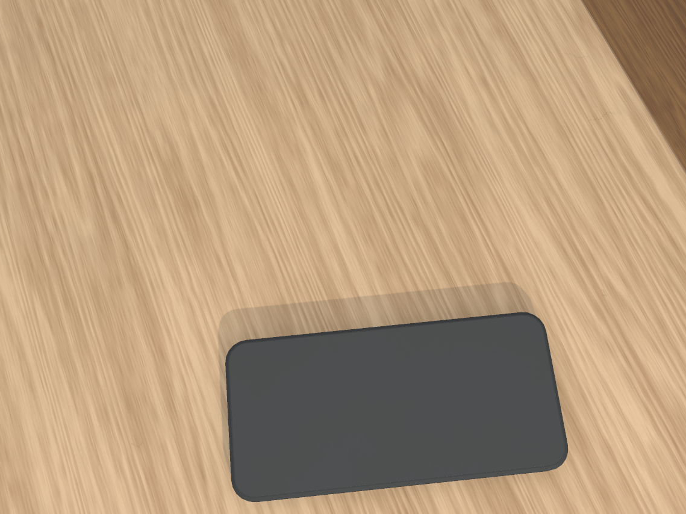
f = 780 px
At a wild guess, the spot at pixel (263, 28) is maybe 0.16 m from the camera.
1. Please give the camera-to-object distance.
0.408 m
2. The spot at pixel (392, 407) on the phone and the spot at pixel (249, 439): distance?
0.063 m
